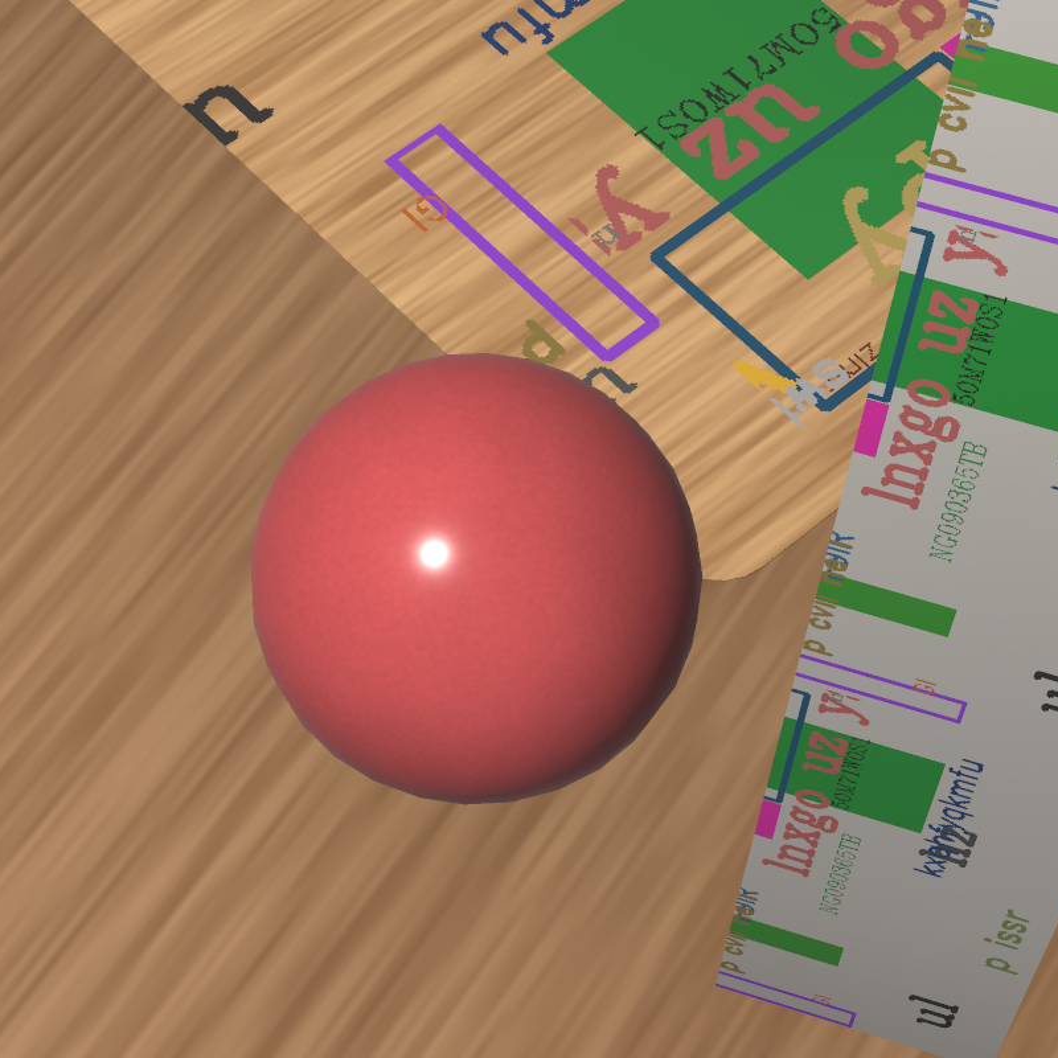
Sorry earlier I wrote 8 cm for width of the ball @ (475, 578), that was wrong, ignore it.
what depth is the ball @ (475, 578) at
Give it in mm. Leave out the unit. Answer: 365
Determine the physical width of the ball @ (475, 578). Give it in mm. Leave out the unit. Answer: 55
